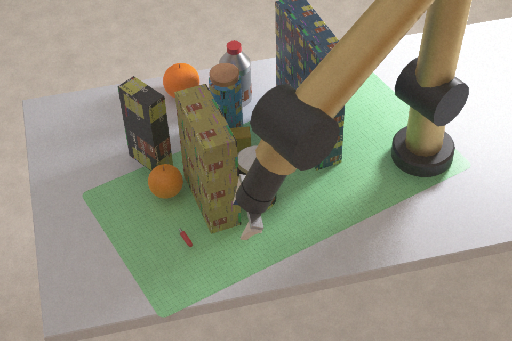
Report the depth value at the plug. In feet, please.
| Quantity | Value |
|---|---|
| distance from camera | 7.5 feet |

7.5 feet

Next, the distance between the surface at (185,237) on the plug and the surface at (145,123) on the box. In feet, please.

1 foot

